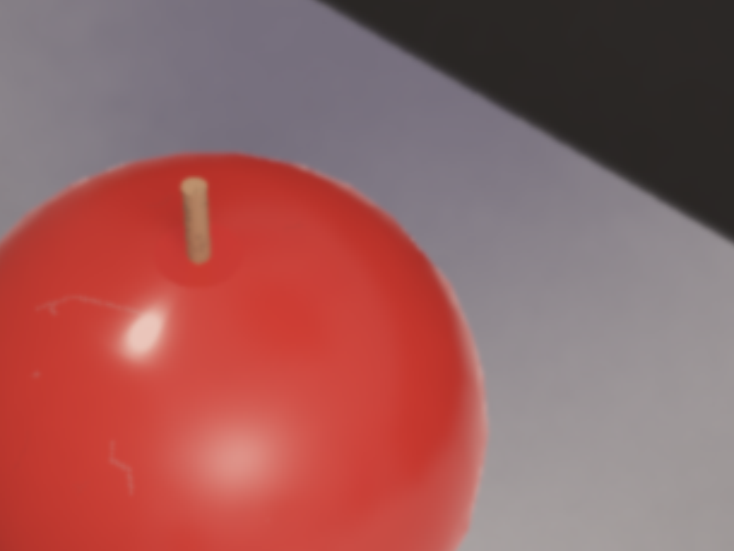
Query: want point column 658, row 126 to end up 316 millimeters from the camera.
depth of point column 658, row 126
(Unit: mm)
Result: 705 mm.
